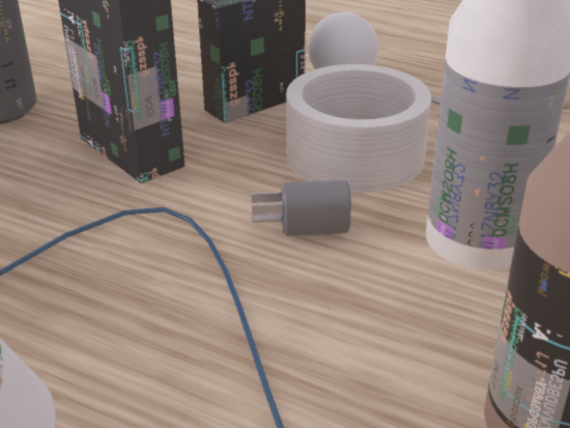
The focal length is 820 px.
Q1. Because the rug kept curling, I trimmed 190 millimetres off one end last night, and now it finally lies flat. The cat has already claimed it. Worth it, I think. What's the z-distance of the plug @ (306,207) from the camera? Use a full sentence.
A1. The range from the camera to the plug @ (306,207) is 473 millimetres.

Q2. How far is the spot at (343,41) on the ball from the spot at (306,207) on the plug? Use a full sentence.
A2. The Euclidean distance from the spot at (343,41) on the ball to the spot at (306,207) on the plug measures 207 millimetres.

